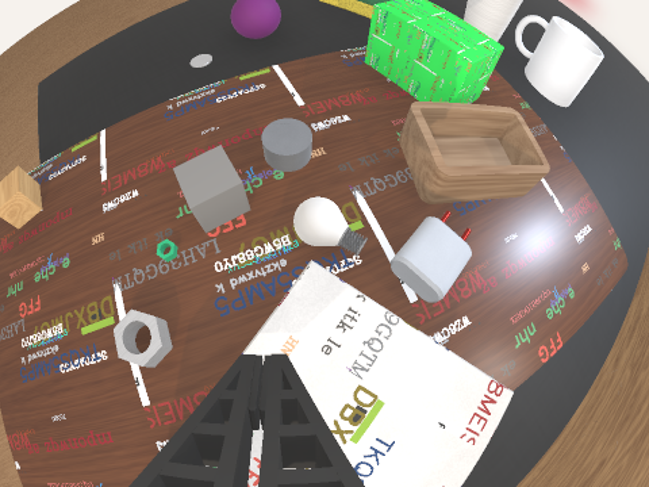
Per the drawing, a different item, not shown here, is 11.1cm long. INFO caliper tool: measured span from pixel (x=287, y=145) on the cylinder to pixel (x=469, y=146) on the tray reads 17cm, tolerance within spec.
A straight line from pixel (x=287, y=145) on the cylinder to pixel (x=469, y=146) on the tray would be 17cm long.
